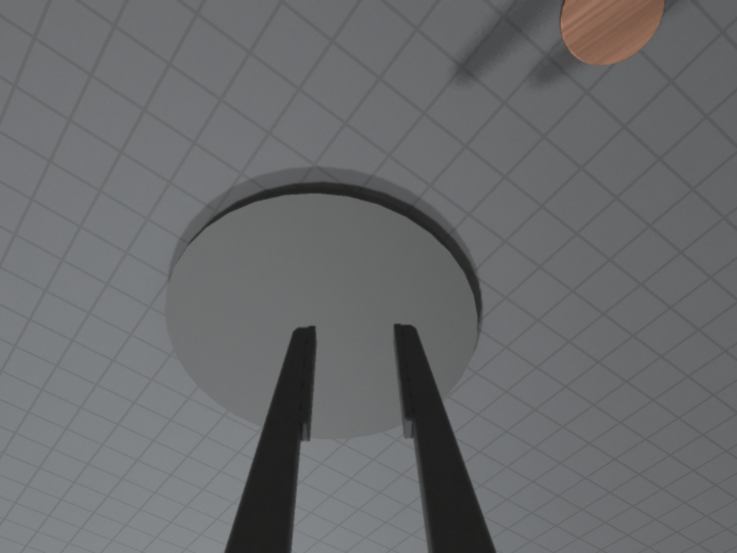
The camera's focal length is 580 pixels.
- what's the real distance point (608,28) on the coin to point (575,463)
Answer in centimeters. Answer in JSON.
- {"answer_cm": 16.3}
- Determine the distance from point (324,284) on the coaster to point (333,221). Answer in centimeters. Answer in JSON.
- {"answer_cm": 2.2}
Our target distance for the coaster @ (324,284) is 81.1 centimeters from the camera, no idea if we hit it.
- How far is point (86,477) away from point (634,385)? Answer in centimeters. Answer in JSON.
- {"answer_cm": 21.8}
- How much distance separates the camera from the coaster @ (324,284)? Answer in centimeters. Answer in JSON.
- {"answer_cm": 17.8}
